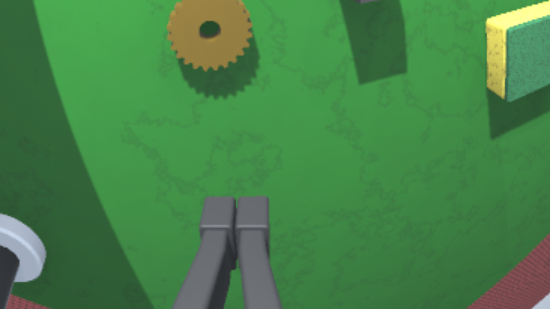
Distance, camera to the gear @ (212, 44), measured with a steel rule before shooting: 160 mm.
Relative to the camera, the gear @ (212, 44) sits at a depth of 160 mm.
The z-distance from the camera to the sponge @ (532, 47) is 180 mm.
